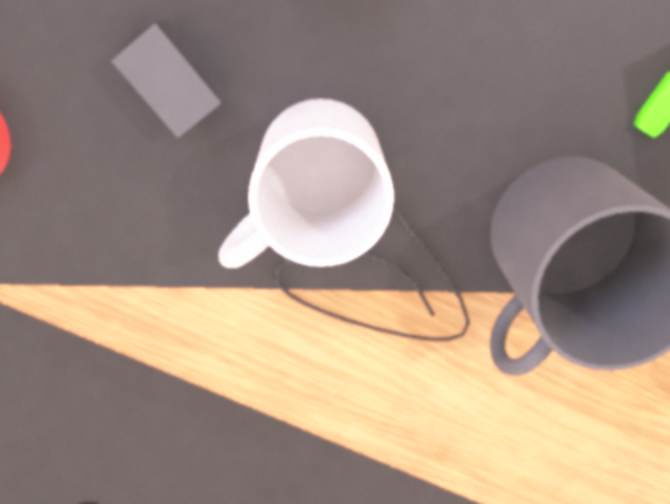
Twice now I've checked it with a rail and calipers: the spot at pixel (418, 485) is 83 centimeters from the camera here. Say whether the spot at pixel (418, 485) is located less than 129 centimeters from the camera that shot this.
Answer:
Yep
